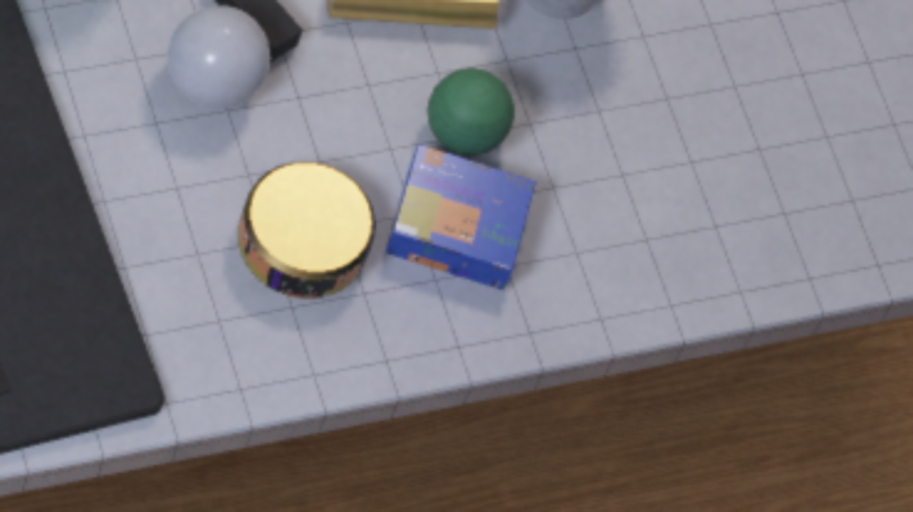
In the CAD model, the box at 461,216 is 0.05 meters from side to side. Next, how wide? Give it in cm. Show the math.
Actual size = 5.0 cm (your figure)
There's nothing to calculate: the width is 5.0 cm.
